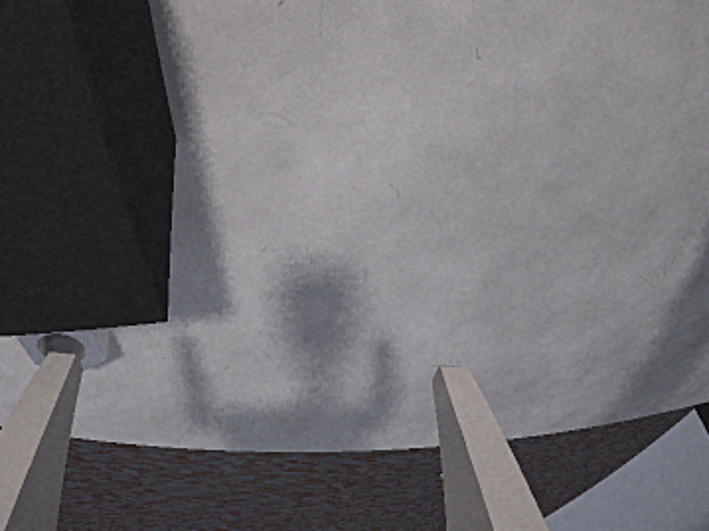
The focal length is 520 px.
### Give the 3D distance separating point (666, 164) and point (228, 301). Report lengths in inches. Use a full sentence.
The 3D distance between point (666, 164) and point (228, 301) comes to 9.6 in.

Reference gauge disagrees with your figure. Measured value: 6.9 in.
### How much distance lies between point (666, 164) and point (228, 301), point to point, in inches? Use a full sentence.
The direct distance between point (666, 164) and point (228, 301) works out to 6.9 in.

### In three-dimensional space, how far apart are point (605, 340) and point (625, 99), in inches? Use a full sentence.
Between point (605, 340) and point (625, 99), the distance is 6.3 in.

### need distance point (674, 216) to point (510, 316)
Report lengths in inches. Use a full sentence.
Measured in 3D, the distance from point (674, 216) to point (510, 316) is 3.5 in.

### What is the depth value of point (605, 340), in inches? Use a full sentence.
Point (605, 340) is at a depth of 10.6 in.

